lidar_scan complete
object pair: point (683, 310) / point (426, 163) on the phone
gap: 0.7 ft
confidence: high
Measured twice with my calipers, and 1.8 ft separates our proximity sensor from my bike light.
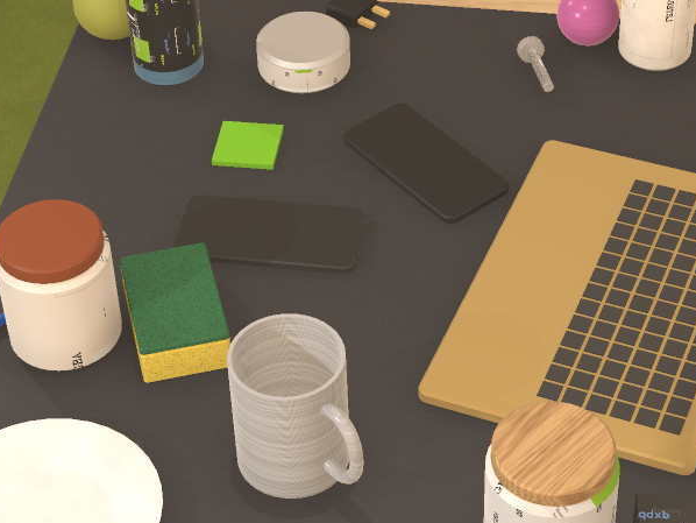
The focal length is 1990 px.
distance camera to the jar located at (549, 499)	3.3 ft
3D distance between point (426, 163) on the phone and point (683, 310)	0.7 ft
